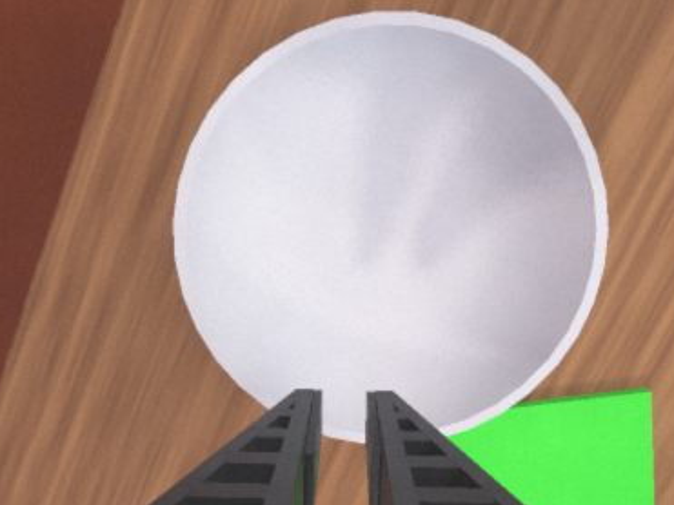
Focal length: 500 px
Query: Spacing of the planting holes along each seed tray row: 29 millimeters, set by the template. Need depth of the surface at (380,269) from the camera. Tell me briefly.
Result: Roughly 156 millimeters from the viewpoint.
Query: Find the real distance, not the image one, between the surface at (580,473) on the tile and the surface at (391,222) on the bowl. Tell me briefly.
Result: Looks like 106 millimeters.
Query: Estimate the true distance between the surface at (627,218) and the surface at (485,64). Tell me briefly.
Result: Looks like 70 millimeters.
